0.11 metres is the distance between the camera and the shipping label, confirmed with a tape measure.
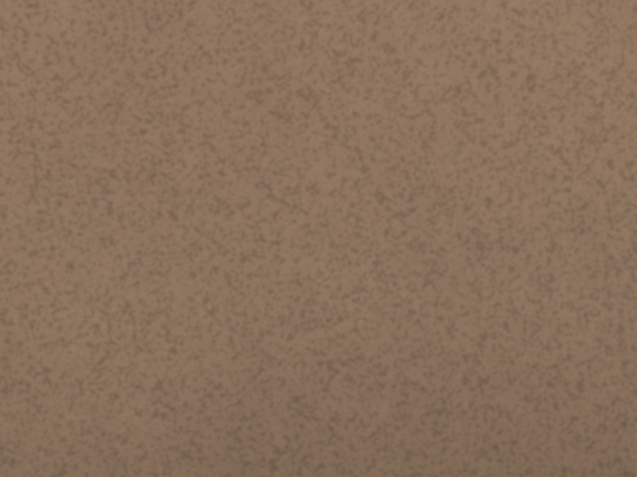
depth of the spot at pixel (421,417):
0.72 metres
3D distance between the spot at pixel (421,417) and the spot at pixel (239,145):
0.07 metres
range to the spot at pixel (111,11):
0.68 metres
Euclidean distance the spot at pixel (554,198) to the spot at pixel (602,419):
0.05 metres
